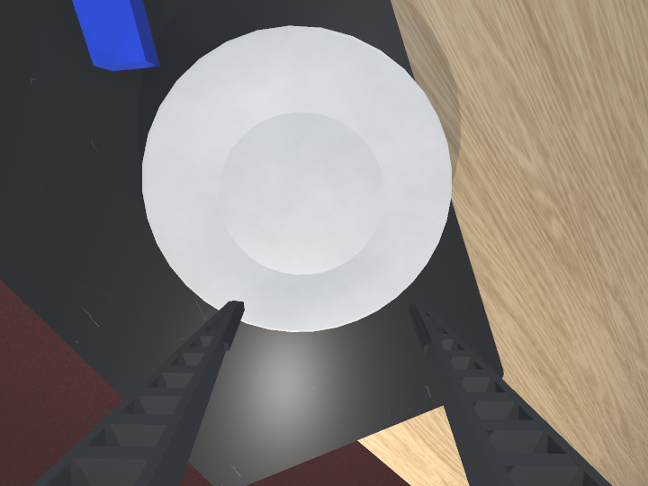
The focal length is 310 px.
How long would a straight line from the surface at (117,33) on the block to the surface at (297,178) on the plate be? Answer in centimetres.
15.5
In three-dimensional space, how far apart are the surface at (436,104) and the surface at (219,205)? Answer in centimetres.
20.7
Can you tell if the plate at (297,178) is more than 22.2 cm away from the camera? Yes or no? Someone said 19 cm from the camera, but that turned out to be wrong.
yes
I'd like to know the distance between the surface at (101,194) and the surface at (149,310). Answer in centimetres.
11.8
